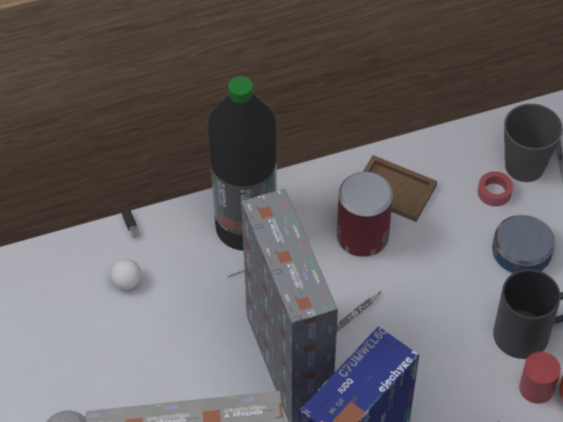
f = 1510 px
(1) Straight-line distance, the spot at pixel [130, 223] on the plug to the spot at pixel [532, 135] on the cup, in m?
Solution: 0.6 m.
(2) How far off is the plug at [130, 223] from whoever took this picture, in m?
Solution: 2.14 m.
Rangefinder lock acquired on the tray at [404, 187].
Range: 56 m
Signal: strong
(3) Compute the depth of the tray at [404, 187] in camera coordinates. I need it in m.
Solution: That 56 m doesn't fit this picture. I'd estimate 2.19 m.
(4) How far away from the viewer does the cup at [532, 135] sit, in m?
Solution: 2.2 m.
